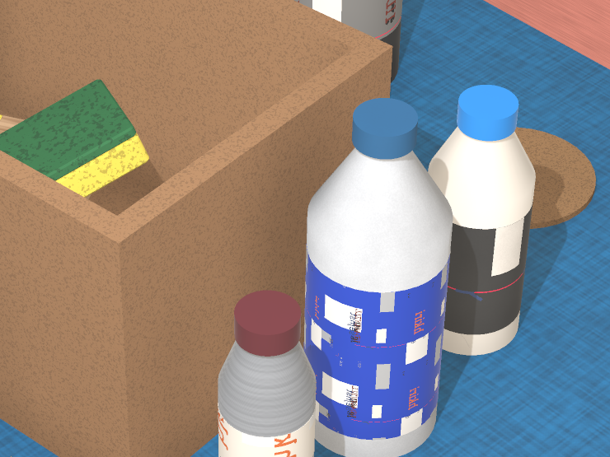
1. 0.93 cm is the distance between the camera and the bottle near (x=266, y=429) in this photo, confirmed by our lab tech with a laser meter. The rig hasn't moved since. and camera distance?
Roughly 0.93 meters. The 0.93 cm figure must have the wrong number or unit.
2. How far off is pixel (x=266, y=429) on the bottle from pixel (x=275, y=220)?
About 0.12 meters apart.
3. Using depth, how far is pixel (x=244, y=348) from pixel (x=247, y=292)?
Roughly 0.1 meters.
